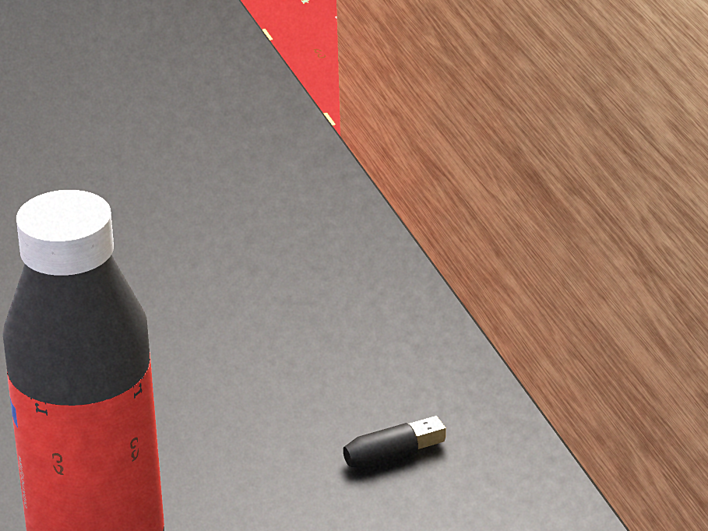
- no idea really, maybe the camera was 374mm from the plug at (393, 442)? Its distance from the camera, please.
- Around 924mm.
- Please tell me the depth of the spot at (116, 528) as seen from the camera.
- Estimated at 853mm.
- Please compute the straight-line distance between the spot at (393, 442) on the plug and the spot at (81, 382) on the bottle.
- Somewhere around 151mm.
